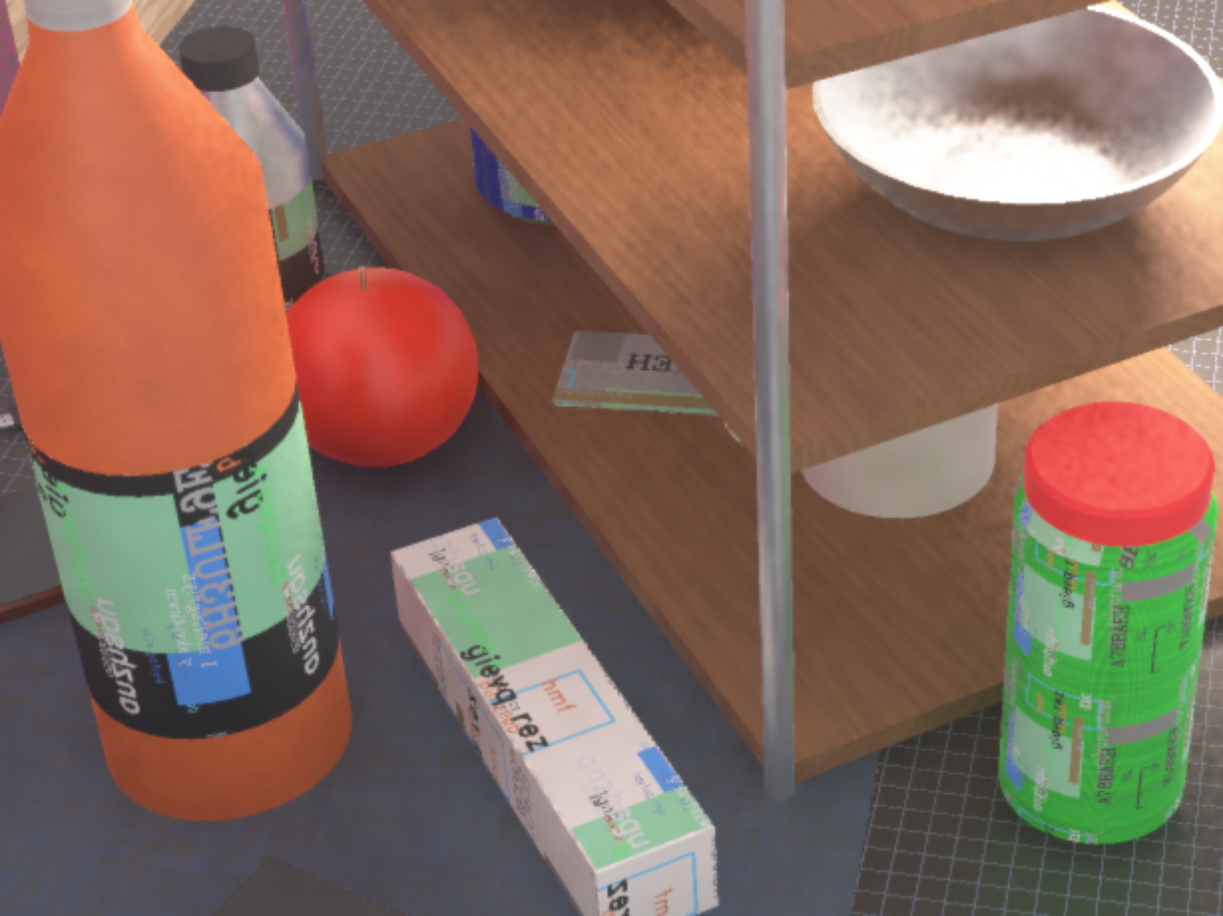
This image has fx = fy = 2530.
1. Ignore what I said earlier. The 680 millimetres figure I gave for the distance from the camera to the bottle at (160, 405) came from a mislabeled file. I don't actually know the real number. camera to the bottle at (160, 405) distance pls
Approximately 777 millimetres
